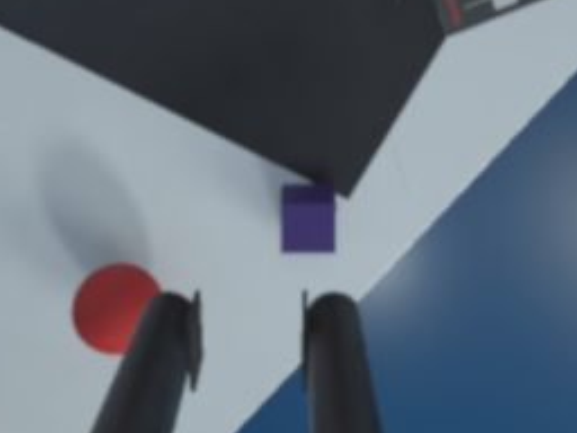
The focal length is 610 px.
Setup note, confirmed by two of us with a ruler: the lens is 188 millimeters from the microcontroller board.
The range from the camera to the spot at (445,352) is 1178 millimeters.
